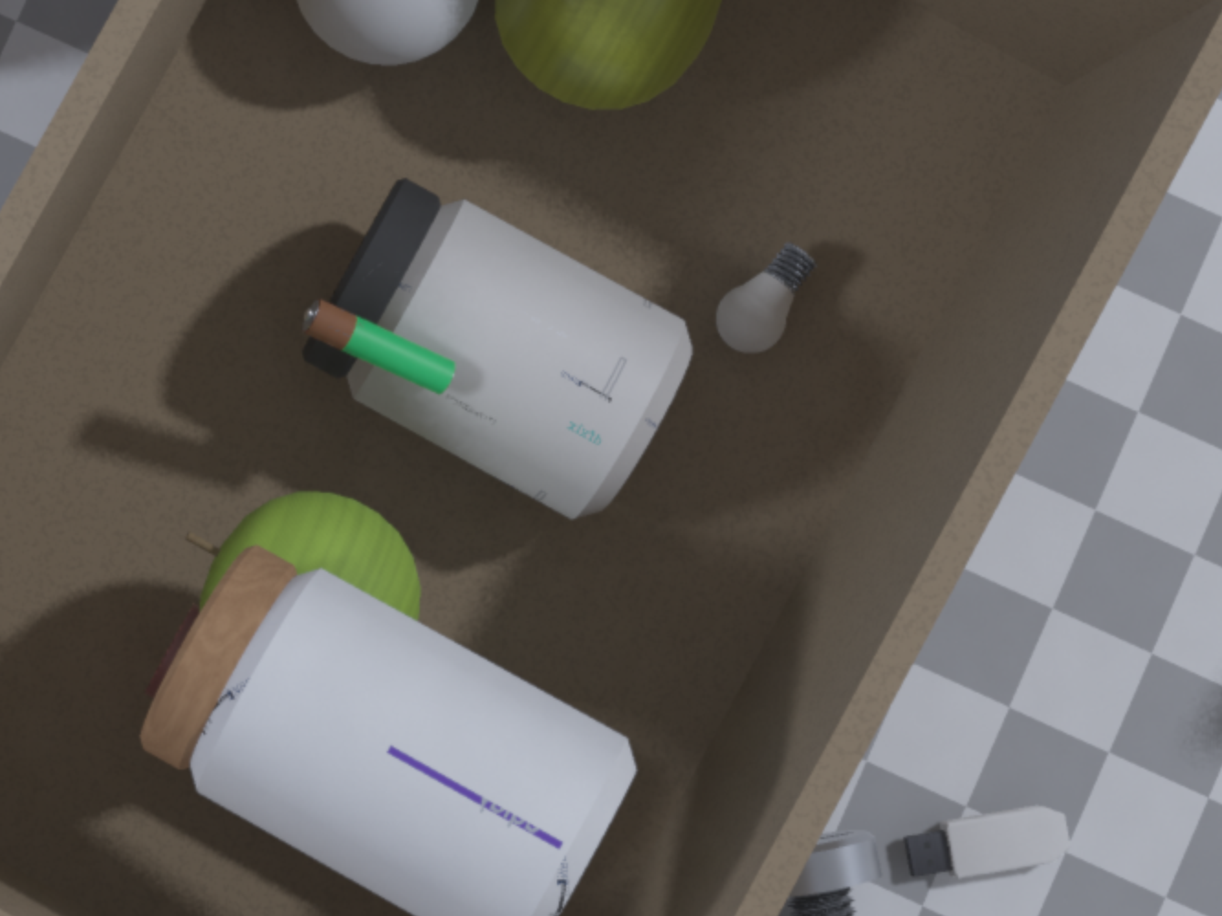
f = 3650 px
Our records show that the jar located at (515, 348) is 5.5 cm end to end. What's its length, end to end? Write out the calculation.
Physical span = 5.5 cm (from the question)
There's nothing to calculate: the length is 5.5 cm.
